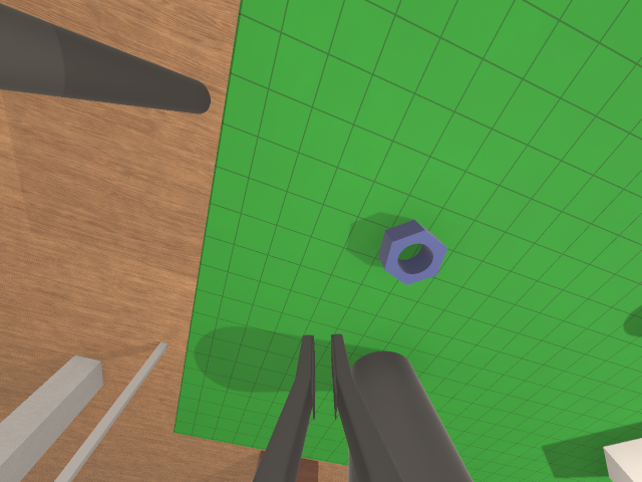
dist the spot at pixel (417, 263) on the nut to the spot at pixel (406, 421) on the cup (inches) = 4.5
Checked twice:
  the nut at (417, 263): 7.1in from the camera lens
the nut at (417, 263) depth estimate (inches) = 7.1
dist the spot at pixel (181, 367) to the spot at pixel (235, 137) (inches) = 61.1
